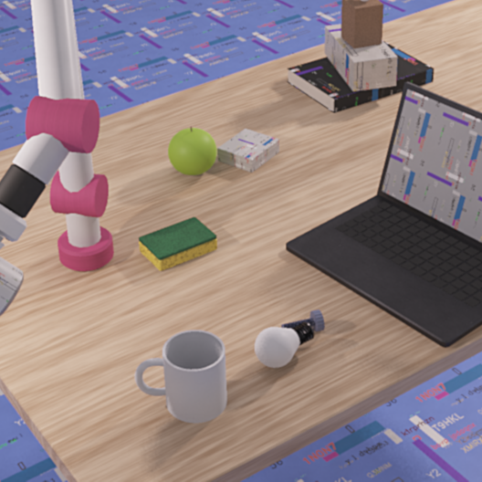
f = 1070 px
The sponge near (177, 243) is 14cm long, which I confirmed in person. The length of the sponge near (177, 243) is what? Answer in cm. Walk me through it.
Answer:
Physical size: about 14.0 cm (as stated)
No estimate is needed, so the answer is 14.0 cm.
